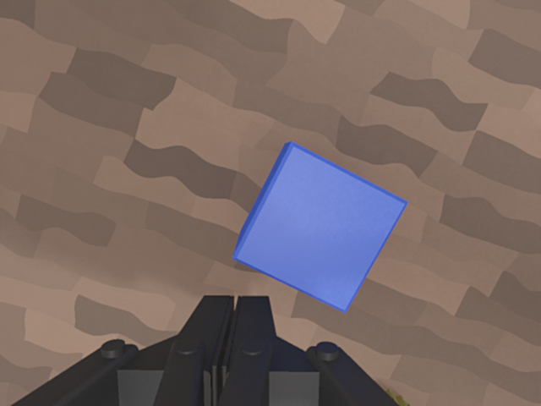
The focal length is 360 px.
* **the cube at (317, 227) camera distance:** 9.1 centimetres
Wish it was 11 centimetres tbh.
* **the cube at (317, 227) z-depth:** 9.1 centimetres
